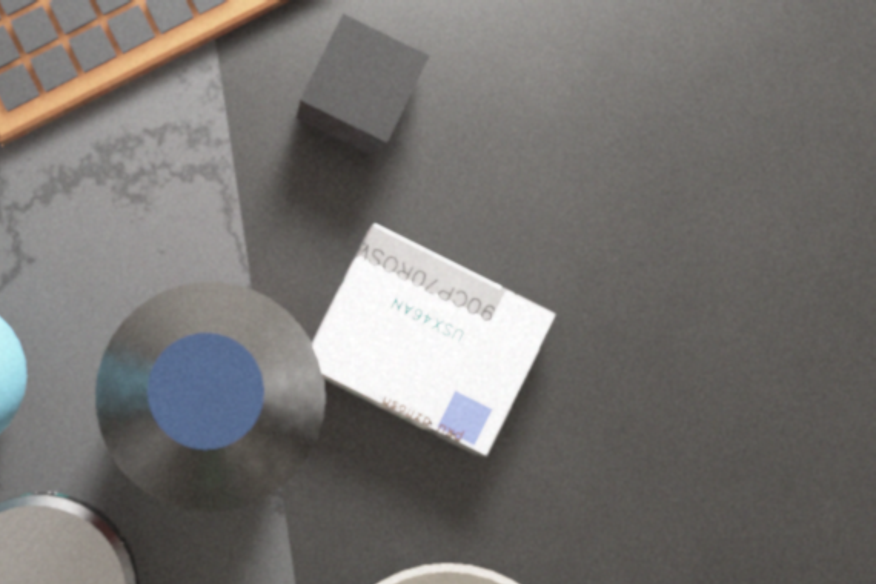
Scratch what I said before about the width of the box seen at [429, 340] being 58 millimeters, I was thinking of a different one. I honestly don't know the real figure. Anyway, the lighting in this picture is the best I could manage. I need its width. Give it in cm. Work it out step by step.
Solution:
Distance ~ 68.0 cm
Opposite edges: (336, 295), (519, 386)
Size in the image = sqrt((519 - 336)**2 + (386 - 295)**2) = 204 px
Focal length ~ 1580 px
Real size = distance * size in the image / focal length = 68.0 * 204 / 1580 = 8.8 cm
